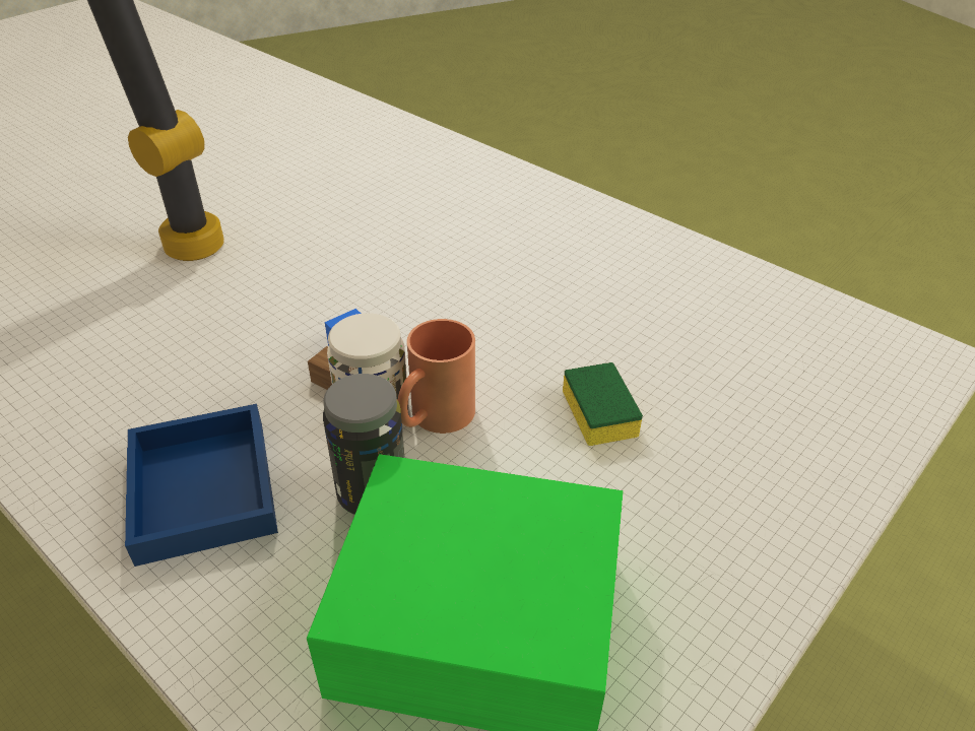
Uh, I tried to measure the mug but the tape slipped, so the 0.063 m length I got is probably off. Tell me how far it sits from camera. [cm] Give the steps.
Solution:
True span ≈ 11.7 cm
Opposite edges: (436, 319), (436, 432)
Span in pixels = 432 − 319 = 113 px
Focal length ≈ 820 px
Depth = focal length × true span ÷ span in pixels = 820 × 11.7 ÷ 113 = 84.9 cm
